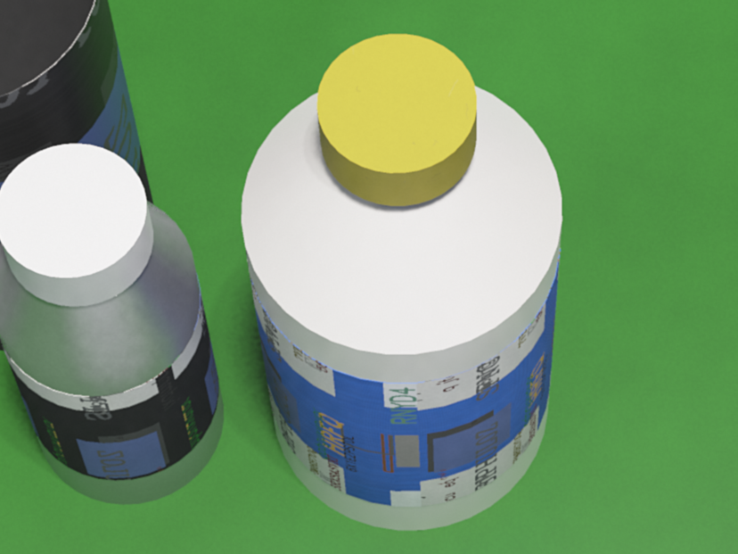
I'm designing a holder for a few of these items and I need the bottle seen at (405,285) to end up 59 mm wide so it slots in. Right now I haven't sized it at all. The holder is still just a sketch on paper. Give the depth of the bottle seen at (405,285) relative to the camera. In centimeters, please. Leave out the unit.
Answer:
50.6
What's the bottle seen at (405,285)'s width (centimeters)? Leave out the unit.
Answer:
6.2
